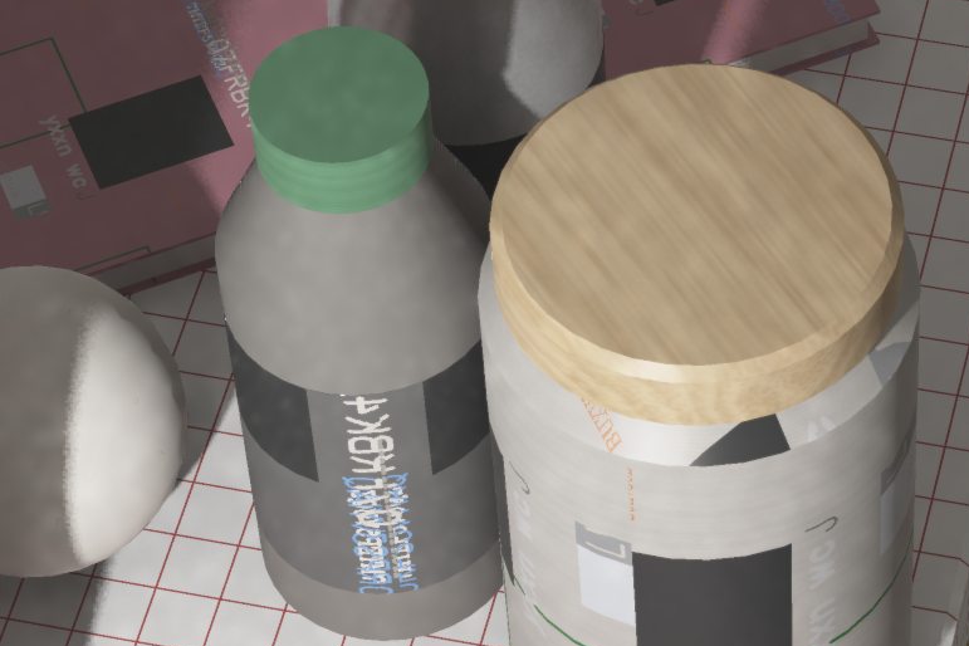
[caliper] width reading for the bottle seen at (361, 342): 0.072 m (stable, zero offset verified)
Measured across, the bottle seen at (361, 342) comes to 0.072 m.
